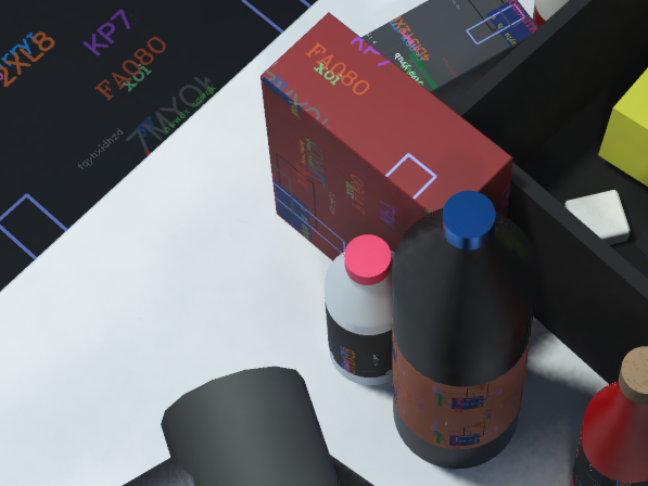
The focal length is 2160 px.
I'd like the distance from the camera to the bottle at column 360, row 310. 1408 millimeters
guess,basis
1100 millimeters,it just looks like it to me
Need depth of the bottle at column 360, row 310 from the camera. 1408 millimeters
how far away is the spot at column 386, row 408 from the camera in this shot 1504 millimeters
